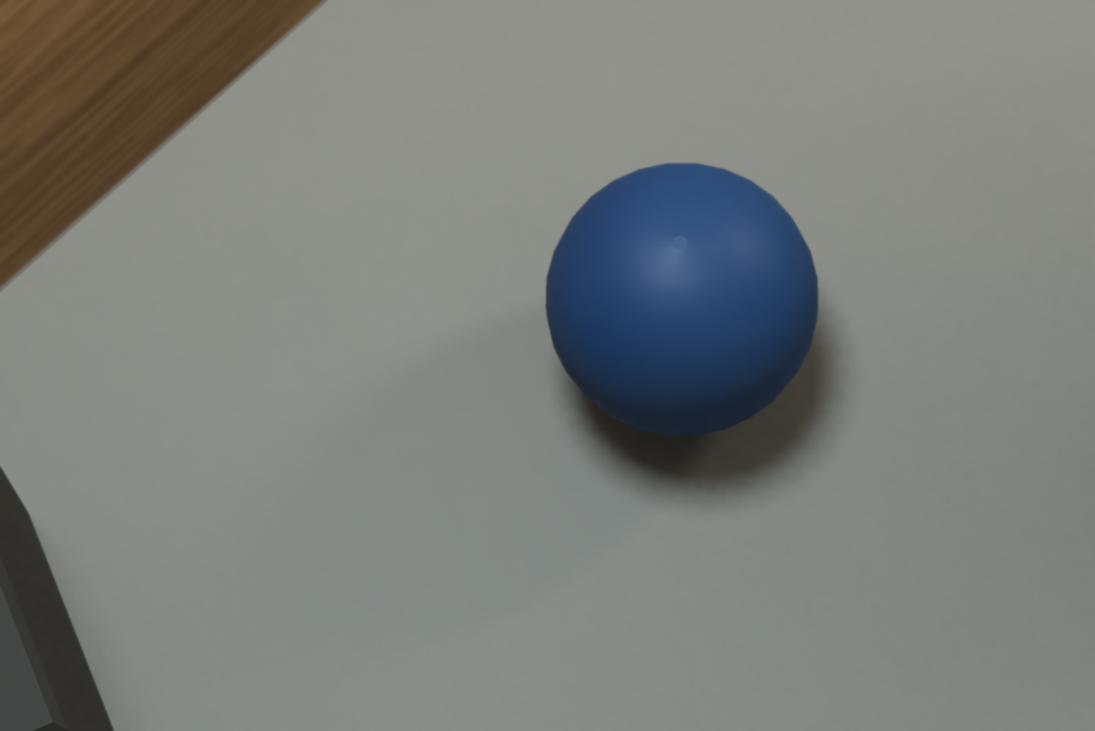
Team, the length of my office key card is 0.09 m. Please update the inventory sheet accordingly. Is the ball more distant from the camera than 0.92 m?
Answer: Nope.
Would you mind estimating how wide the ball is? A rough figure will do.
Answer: ~0.07 m.
